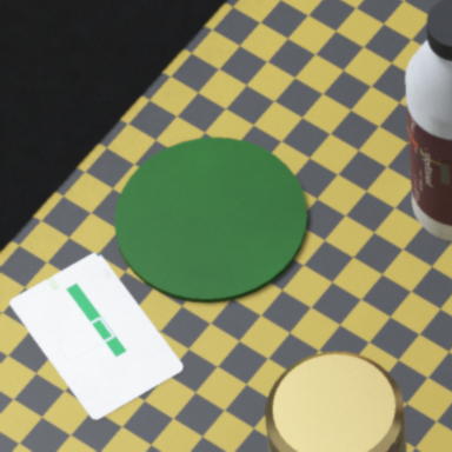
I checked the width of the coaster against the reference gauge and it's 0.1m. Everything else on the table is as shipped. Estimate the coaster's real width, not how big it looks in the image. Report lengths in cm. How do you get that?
True span = 10.0 cm (from the question)
Answer: 10.0 cm
